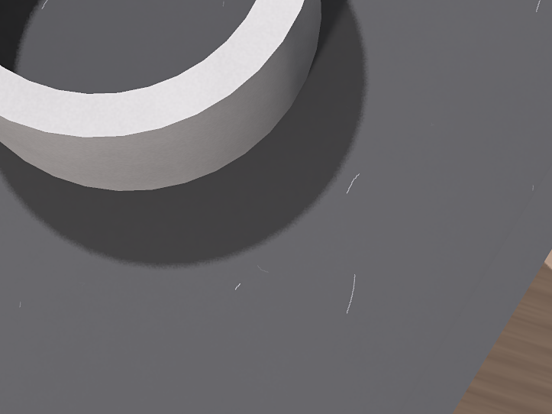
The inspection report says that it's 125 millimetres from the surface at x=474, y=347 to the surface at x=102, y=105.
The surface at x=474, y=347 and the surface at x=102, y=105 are 125 millimetres apart.
